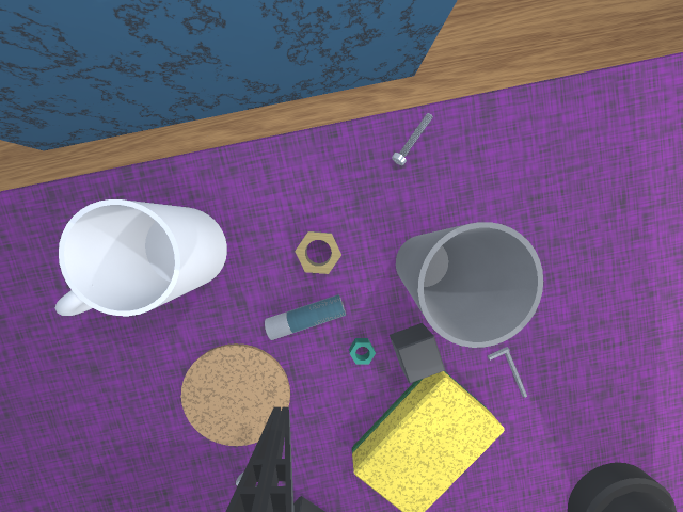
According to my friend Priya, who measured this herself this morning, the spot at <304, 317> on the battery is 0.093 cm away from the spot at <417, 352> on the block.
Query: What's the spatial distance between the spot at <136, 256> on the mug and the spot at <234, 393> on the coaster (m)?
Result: 0.138 meters
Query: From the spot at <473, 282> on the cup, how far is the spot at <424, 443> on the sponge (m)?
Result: 0.141 meters
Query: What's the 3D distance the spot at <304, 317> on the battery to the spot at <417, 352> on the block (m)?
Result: It looks closer to 0.093 meters, so I'd double-check that 0.093 cm.
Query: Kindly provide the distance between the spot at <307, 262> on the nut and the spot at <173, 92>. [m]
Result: 0.838 meters
